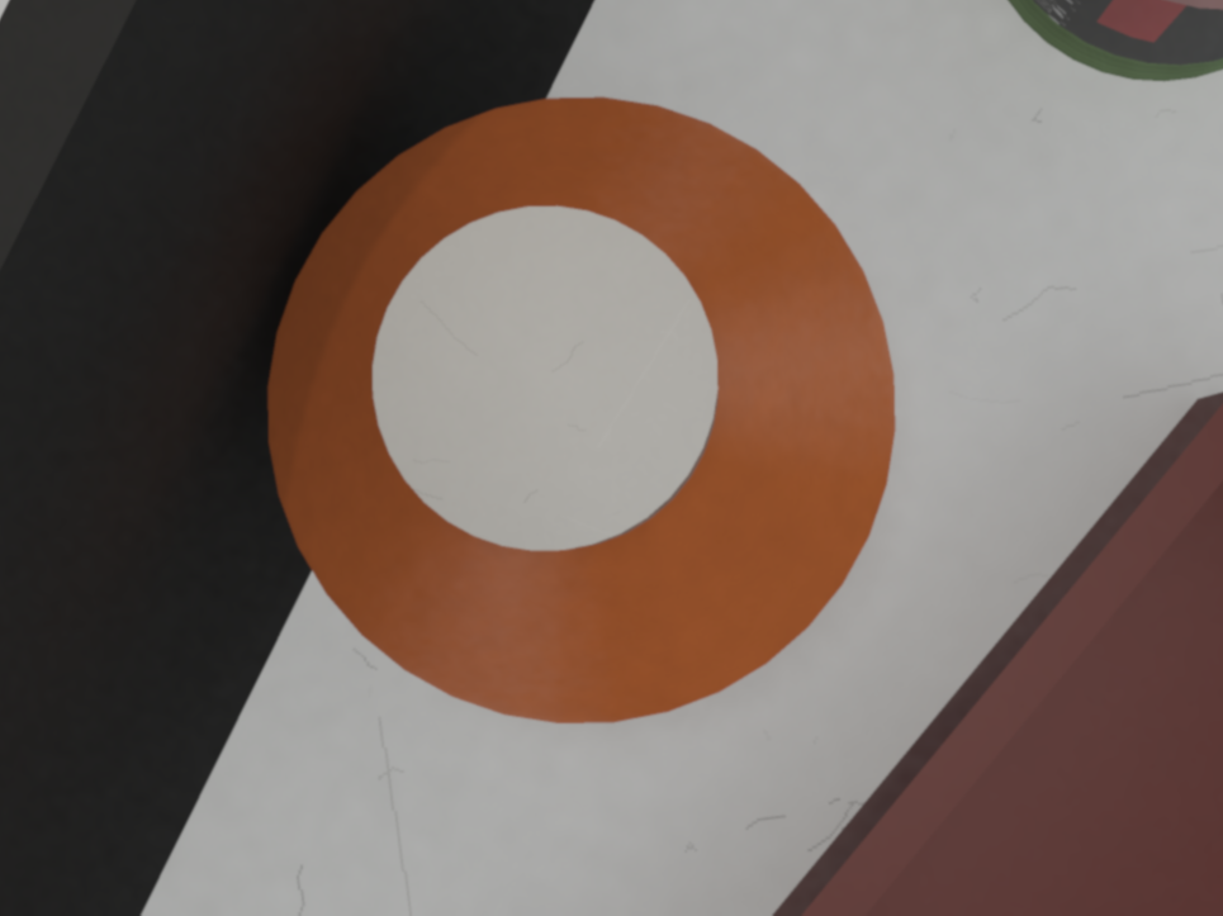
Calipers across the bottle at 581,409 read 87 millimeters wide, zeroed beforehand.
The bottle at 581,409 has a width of 87 millimeters.
